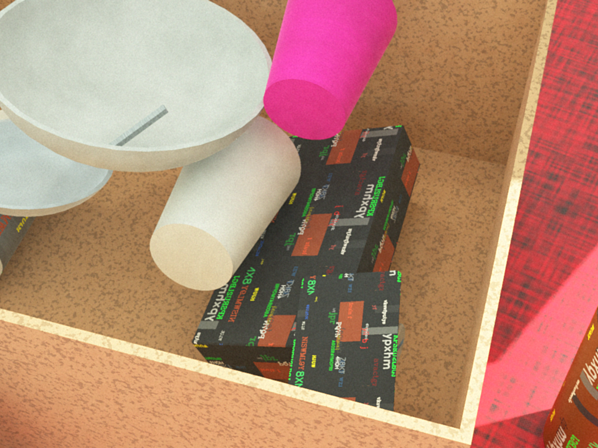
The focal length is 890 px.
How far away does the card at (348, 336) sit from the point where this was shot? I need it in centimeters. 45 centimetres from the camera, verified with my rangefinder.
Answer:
45 centimeters.
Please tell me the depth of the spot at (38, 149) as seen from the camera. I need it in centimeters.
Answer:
57.5 centimeters.
